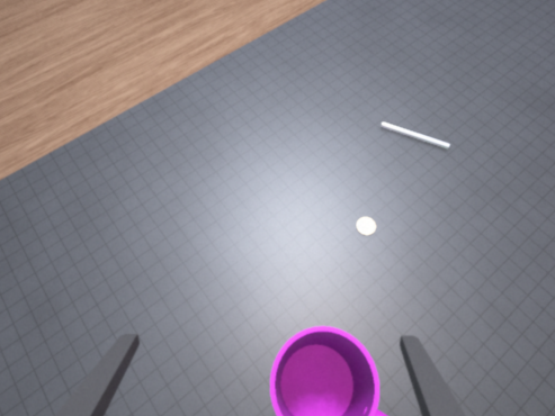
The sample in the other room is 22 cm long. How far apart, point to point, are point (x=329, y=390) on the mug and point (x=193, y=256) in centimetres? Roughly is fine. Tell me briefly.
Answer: 18 cm or so.
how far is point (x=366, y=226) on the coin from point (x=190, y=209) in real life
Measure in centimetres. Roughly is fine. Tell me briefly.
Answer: ~19 cm
